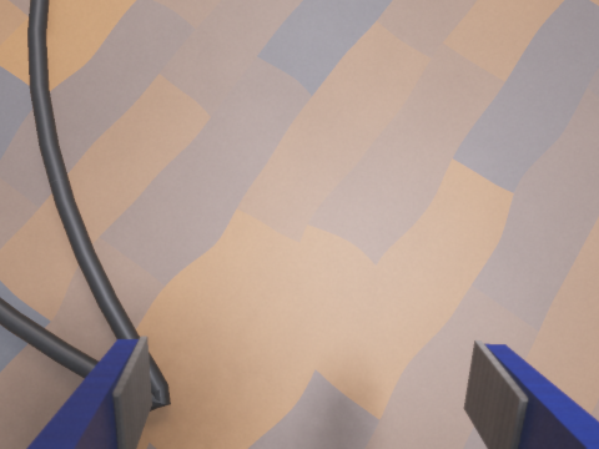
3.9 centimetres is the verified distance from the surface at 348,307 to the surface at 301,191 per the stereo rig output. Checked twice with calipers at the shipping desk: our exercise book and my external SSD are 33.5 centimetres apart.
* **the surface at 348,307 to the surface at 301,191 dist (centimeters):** 3.9
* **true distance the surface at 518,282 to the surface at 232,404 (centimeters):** 9.4
